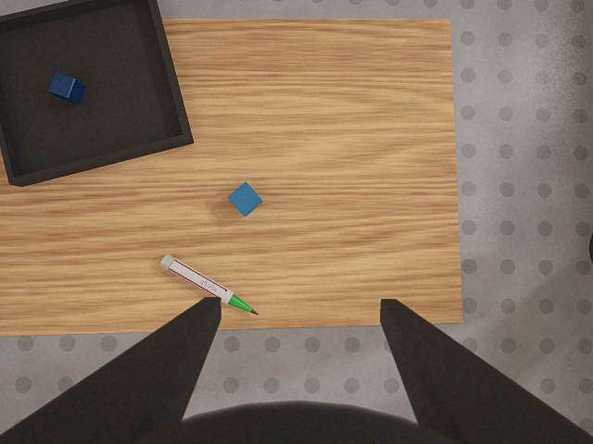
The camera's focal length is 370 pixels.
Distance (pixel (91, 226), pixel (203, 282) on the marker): 15 cm
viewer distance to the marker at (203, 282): 42.1 cm
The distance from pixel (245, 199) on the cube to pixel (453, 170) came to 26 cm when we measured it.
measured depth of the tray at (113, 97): 44.9 cm
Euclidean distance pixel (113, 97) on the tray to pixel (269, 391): 40.1 cm
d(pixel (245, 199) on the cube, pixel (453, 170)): 26 cm
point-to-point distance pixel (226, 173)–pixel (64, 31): 26.1 cm
